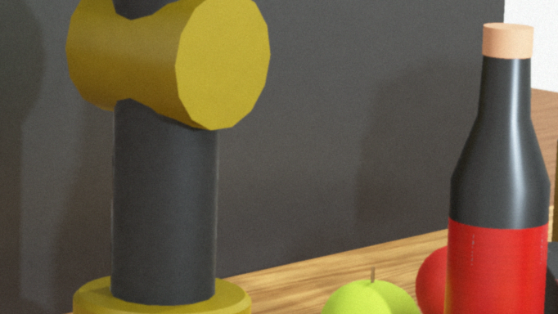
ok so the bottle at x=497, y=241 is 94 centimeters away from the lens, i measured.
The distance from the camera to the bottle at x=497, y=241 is 94 centimeters.
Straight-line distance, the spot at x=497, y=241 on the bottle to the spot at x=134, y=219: 18 centimeters.
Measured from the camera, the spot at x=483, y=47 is 94 centimeters away.
